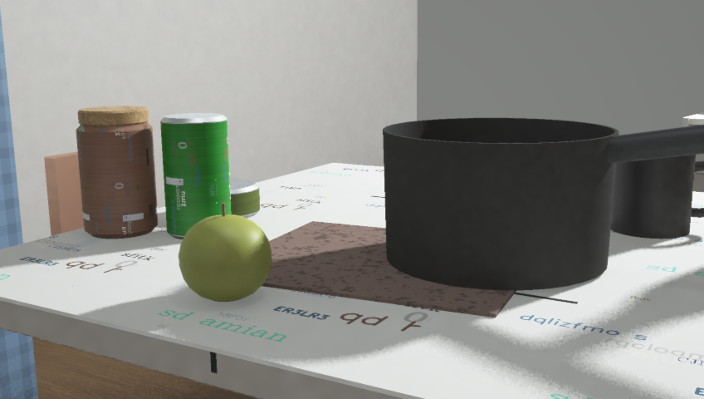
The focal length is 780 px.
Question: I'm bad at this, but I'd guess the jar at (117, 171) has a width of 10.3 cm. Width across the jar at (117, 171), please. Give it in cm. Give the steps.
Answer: Distance ~ 79.4 cm
Endpoints: (79, 174), (155, 169)
Size in pixels = sqrt((155 - 79)**2 + (174 - 169)**2) = 76 px
True size = distance * size in pixels / focal length = 79.4 * 76 / 780 = 7.7 cm
